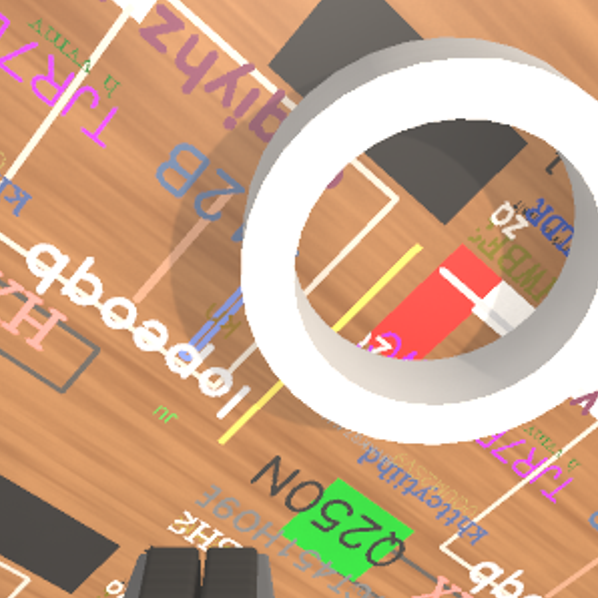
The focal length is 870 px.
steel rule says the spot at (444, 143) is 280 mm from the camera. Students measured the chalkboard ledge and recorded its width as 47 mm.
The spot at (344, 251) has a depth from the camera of 295 mm.
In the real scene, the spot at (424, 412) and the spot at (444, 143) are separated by 86 mm, point to point.
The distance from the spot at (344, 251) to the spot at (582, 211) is 77 mm.
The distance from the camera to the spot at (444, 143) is 280 mm.
